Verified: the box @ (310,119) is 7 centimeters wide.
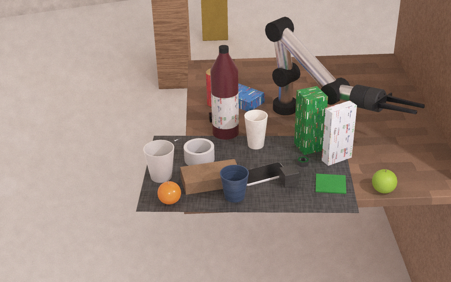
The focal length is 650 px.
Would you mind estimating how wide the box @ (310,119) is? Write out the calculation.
Physical size = 7.0 cm (your figure)
So the width is 7.0 cm.
